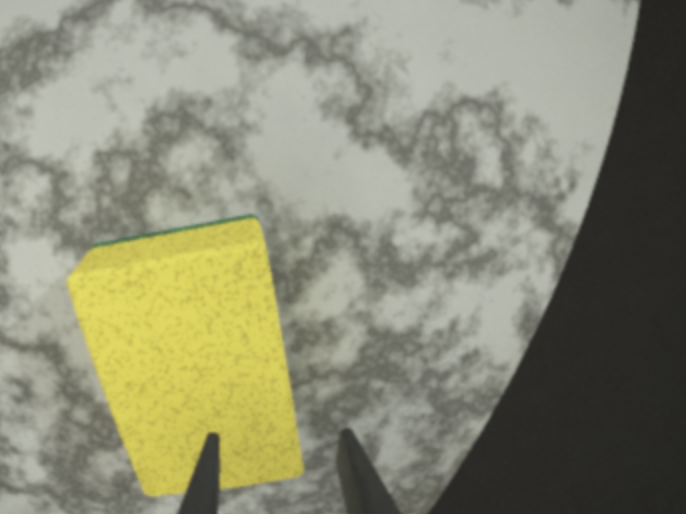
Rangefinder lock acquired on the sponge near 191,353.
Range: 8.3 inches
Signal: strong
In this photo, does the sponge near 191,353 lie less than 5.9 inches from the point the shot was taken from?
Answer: no
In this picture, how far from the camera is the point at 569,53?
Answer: 10.1 inches
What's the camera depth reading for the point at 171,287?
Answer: 7.8 inches
